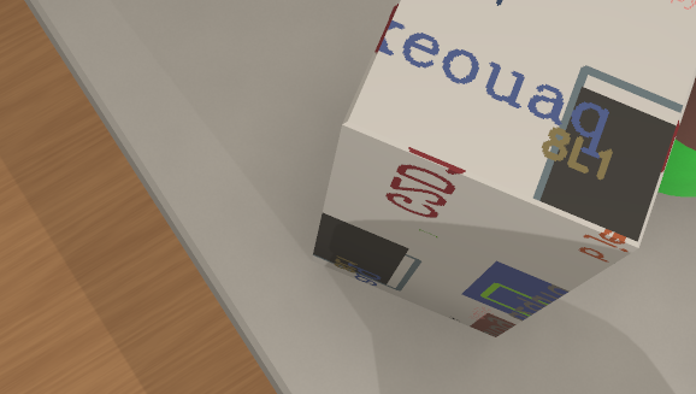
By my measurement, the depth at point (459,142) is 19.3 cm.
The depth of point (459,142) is 19.3 cm.
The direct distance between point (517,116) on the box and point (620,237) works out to 3.1 cm.
